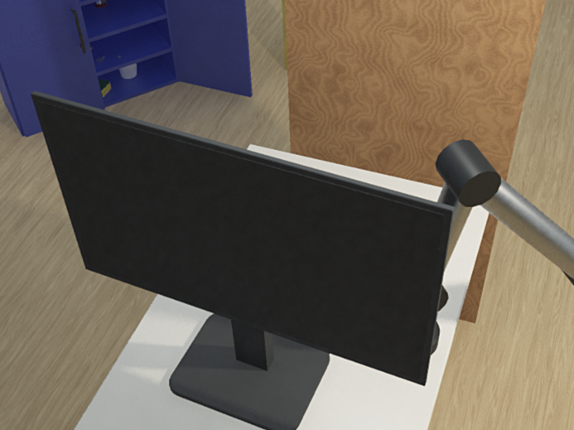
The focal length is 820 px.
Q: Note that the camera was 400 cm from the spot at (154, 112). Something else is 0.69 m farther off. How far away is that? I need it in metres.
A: 4.69 m
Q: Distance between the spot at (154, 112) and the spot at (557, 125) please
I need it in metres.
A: ~1.927 m
